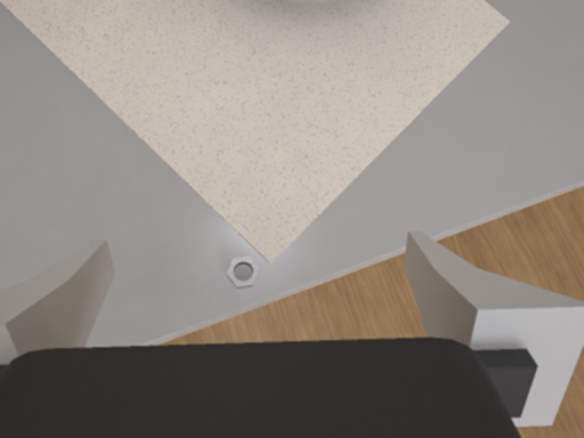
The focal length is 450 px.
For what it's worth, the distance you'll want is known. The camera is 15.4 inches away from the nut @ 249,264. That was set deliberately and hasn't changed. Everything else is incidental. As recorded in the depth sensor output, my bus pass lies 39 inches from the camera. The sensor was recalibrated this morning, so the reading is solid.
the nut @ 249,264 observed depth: 15.4 inches
